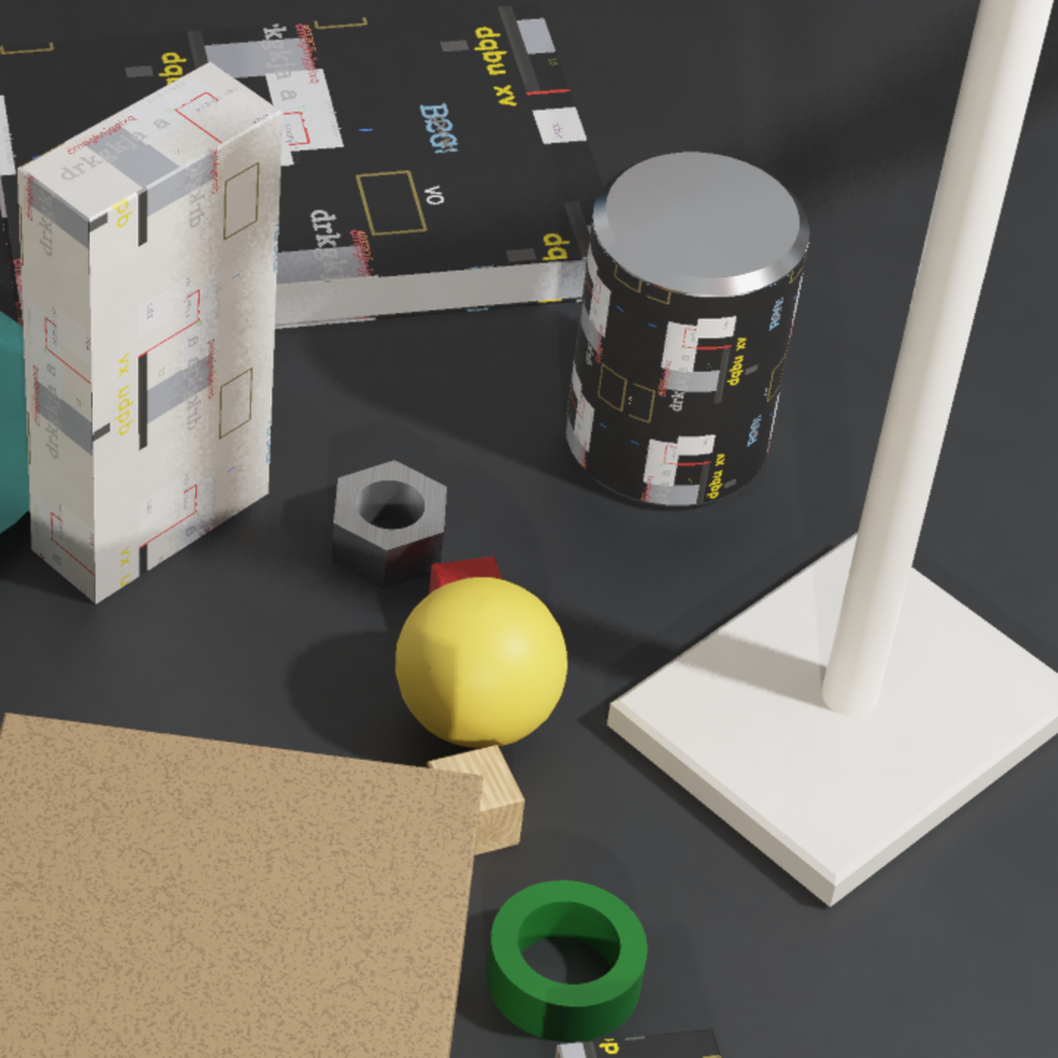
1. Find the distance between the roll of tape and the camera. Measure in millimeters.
1020 mm
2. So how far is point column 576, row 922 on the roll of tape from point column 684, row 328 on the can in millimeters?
211 mm
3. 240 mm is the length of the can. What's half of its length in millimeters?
120 mm
